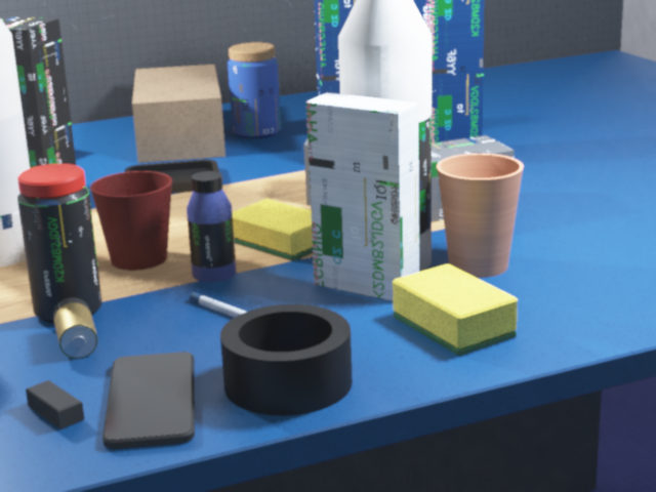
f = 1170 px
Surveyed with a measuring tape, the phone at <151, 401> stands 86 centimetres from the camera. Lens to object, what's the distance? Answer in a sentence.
Measured from the camera, the phone at <151, 401> is 86 centimetres away.
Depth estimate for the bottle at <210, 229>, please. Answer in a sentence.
The bottle at <210, 229> is at a depth of 106.5 centimetres.
